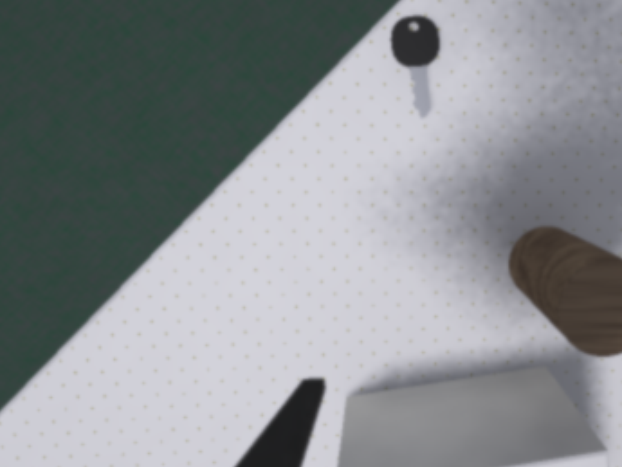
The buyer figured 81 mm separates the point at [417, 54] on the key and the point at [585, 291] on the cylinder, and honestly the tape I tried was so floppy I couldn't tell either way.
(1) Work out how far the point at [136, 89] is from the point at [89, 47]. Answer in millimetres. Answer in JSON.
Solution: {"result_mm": 101}
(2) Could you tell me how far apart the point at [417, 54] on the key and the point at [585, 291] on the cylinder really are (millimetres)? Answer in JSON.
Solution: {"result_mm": 125}
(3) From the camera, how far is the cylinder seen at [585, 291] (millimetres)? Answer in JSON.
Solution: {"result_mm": 180}
